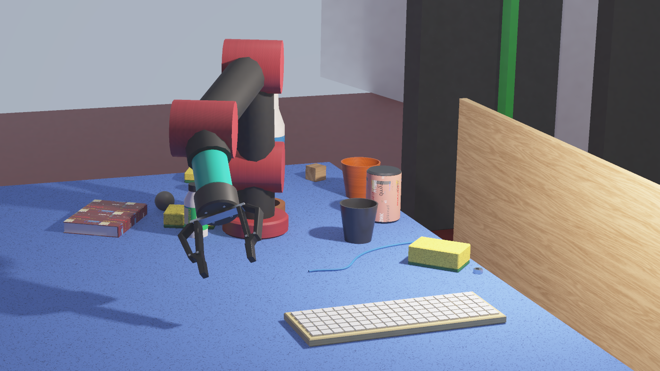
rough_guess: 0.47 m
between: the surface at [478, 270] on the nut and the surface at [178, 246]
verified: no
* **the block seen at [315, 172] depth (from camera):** 3.21 m
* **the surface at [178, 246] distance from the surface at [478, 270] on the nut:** 0.6 m
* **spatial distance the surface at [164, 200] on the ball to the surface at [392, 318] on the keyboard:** 0.8 m
